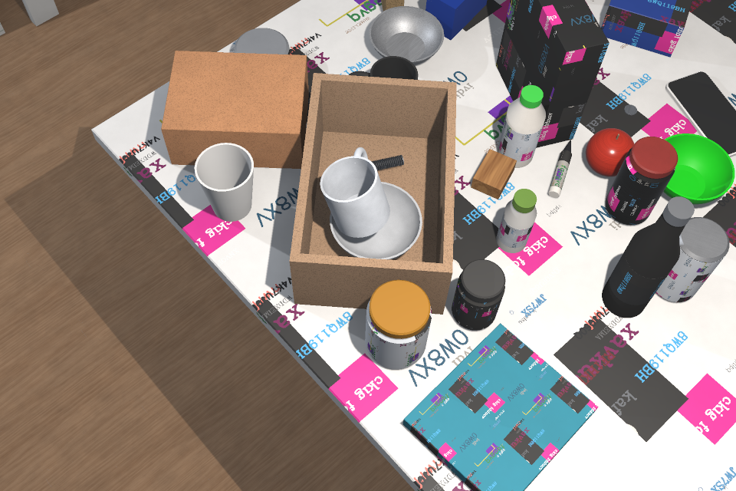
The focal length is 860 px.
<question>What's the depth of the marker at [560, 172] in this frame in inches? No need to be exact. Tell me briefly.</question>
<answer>Around 50 inches.</answer>
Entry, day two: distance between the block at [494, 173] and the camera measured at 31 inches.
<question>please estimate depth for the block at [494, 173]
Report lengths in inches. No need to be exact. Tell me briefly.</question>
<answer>It's 31 inches.</answer>
